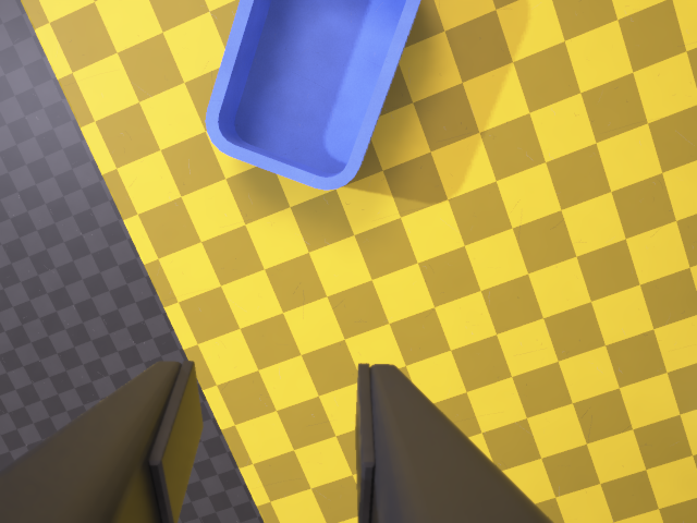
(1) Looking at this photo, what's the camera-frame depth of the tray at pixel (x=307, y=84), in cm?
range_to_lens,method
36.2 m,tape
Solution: I think there's been a mix-up: it looks like 36.2 cm, not 36.2 m.
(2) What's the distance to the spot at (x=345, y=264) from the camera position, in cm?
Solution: That's 38.7 cm.
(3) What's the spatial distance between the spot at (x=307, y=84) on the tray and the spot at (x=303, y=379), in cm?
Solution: 19.6 cm or so.
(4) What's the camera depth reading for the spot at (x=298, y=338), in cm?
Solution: I'd estimate 39.9 cm.
